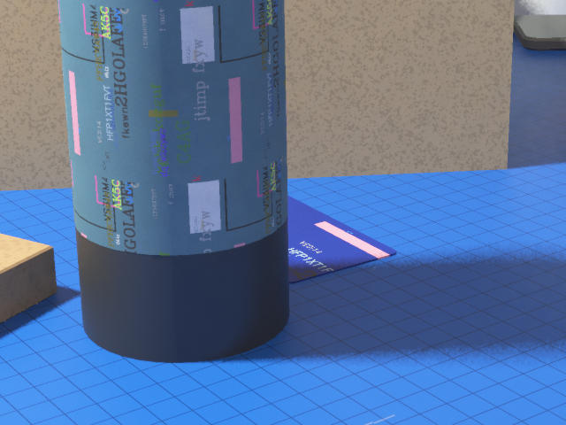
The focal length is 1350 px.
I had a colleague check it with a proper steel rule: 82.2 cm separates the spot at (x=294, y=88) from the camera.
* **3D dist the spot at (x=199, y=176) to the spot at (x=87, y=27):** 7.9 cm
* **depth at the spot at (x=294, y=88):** 82.2 cm
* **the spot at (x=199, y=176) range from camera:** 58.1 cm
